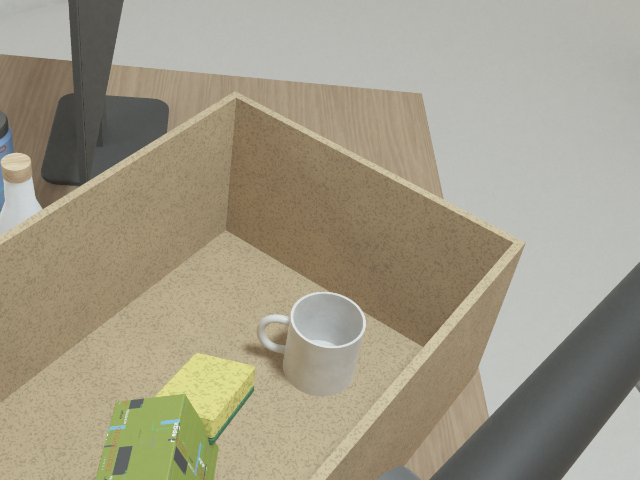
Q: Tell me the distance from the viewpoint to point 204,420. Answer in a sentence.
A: The camera is 777 mm from point 204,420.
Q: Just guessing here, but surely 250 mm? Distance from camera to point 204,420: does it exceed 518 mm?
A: Yes.
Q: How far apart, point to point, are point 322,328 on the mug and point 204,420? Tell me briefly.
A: About 344 mm.
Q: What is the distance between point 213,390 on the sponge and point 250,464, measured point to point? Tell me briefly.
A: approx 197 mm
